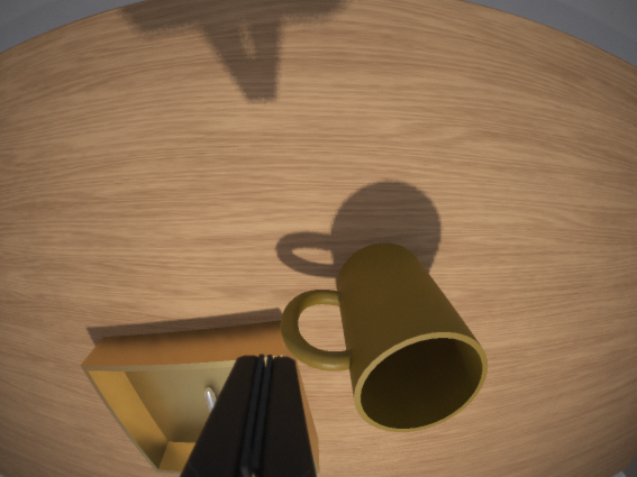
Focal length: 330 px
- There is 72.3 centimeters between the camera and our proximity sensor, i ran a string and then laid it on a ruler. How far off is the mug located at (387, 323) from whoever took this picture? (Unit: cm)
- The mug located at (387, 323) sits 14.5 centimetres from the camera.
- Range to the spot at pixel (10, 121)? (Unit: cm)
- The distance between the lens and the spot at pixel (10, 121) is 18.5 centimetres.
